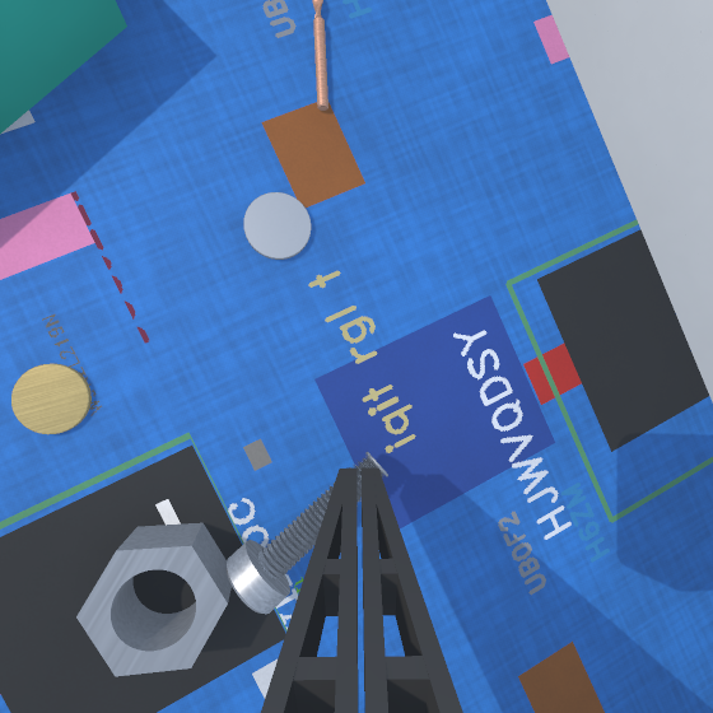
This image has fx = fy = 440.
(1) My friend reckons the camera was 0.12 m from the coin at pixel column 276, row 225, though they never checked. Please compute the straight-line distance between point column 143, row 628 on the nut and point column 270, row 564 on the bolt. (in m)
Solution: ~0.039 m
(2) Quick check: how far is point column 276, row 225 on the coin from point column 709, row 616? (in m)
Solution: ~0.208 m
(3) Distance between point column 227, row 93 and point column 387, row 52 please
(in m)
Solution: ~0.054 m
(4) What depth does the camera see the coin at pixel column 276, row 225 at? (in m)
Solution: ~0.135 m
